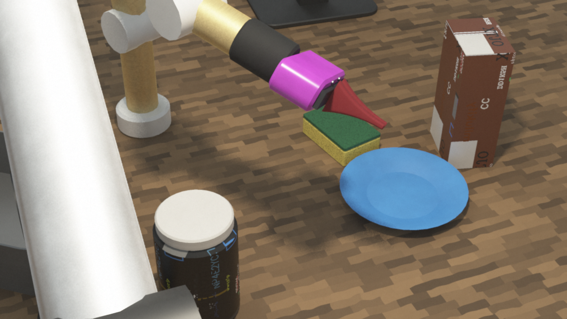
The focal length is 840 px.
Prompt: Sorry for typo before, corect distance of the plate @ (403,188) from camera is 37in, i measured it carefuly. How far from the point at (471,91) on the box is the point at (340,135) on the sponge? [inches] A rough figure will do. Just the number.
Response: 6

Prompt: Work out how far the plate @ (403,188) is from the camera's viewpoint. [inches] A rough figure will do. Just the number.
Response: 37

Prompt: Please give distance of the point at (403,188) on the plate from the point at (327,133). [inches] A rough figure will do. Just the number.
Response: 4

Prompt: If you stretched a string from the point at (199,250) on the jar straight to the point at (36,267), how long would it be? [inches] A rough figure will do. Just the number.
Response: 14

